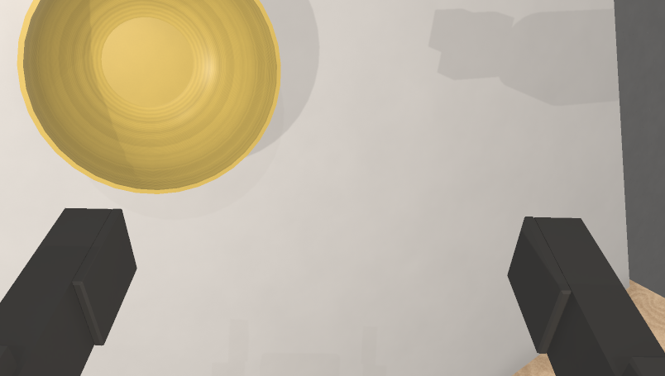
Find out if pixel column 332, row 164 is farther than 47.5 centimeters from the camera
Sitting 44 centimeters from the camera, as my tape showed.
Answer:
no
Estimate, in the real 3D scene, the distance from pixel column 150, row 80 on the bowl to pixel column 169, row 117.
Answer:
roughly 2.8 centimeters
